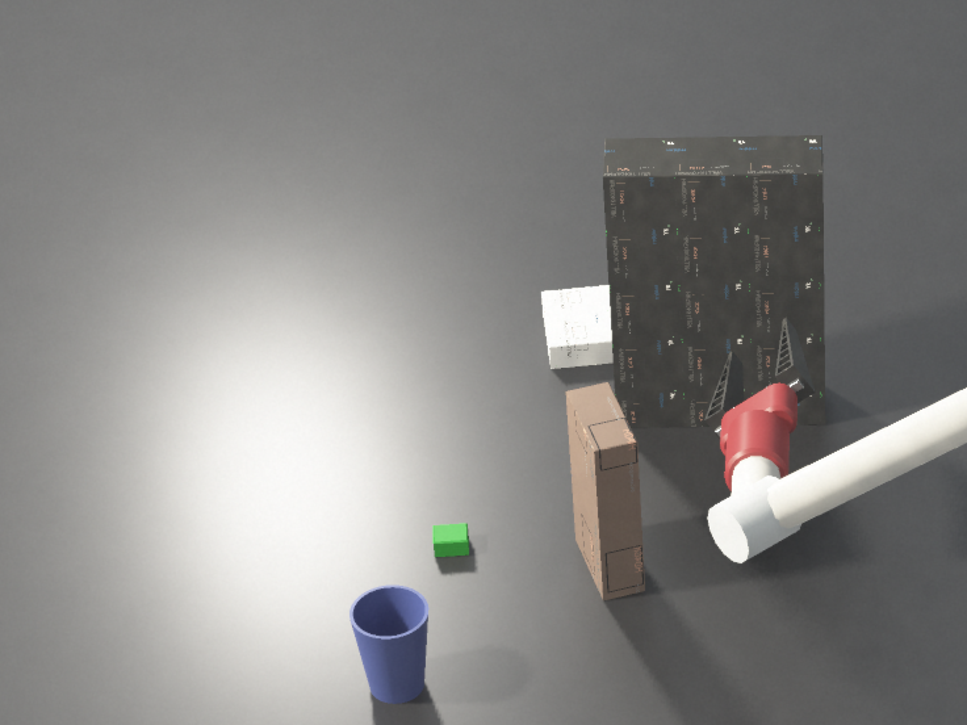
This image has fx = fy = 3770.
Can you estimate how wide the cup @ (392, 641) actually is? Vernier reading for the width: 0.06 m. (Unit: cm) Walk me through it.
True size: about 6.0 cm (given)
Answer: 6.0 cm
